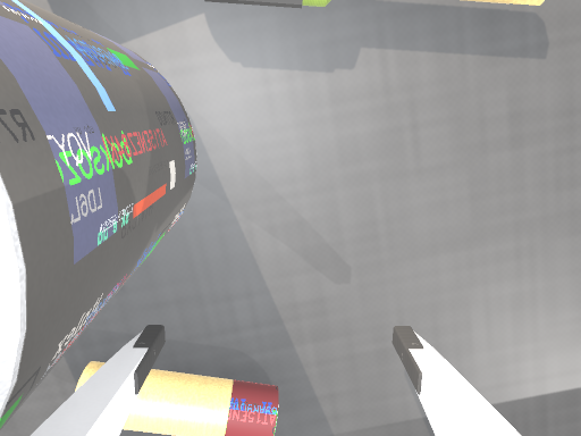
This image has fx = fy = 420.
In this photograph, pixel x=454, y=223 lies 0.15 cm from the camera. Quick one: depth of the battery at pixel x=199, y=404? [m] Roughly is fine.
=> approx. 0.15 metres
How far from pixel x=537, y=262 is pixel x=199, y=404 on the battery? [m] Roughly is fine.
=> approx. 0.14 metres
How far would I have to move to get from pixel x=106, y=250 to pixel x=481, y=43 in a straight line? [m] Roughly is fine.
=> approx. 0.13 metres
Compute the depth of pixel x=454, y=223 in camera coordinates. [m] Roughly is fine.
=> About 0.15 metres, going by the photo. Is 0.15 cm a typo?
